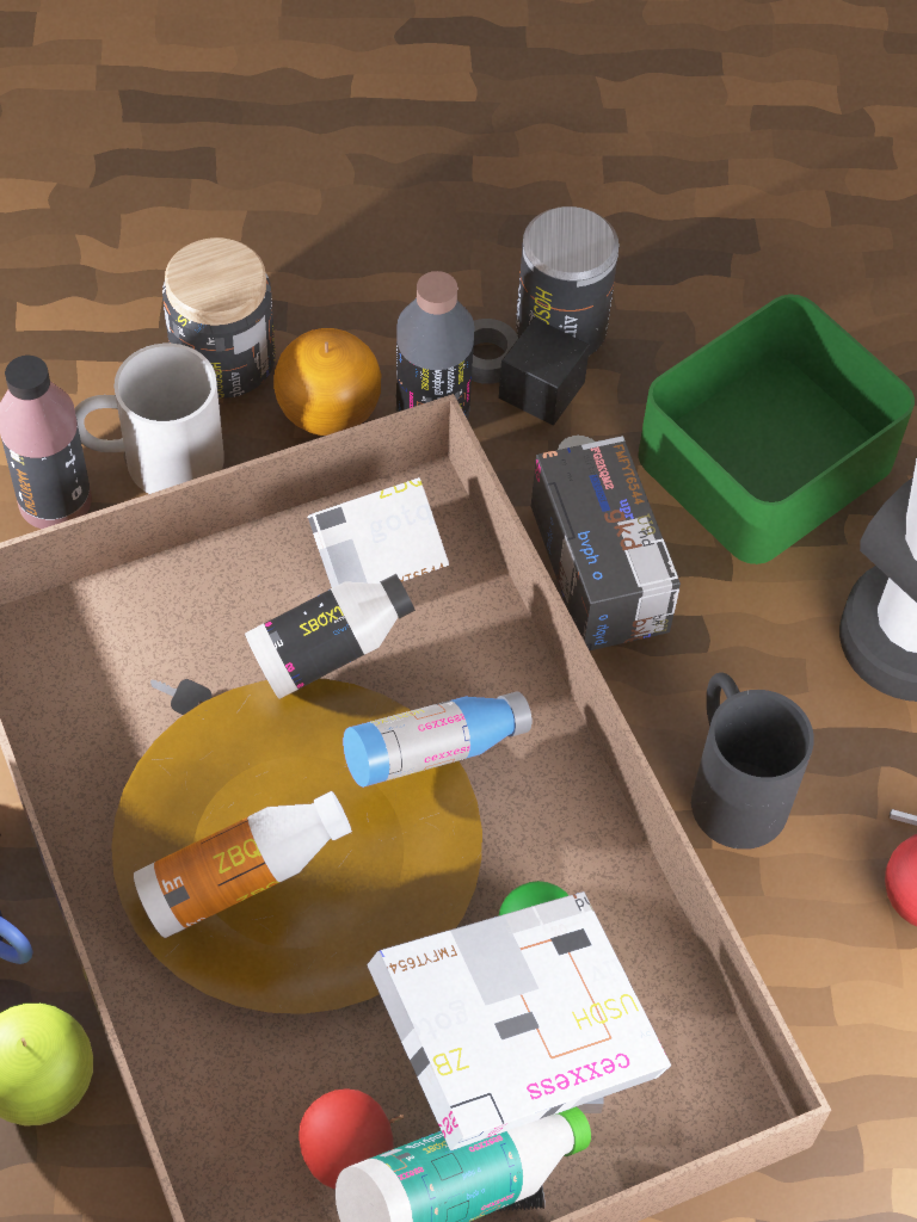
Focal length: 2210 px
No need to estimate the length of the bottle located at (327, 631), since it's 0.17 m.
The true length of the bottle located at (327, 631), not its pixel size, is 0.17 m.
